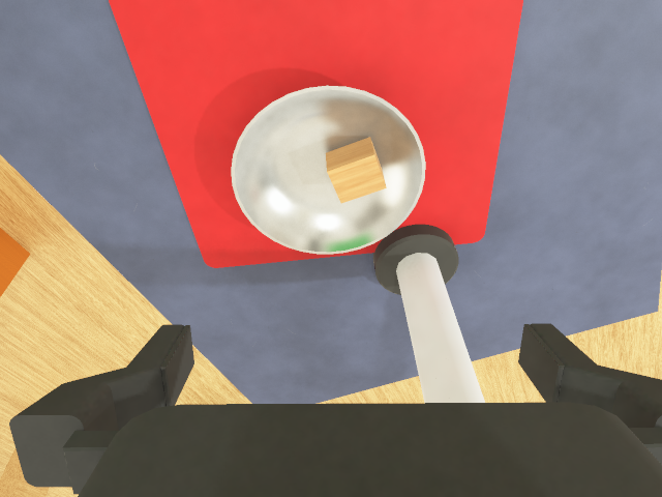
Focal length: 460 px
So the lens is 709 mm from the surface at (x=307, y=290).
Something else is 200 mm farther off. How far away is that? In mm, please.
909

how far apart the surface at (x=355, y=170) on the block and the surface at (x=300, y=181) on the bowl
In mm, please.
89

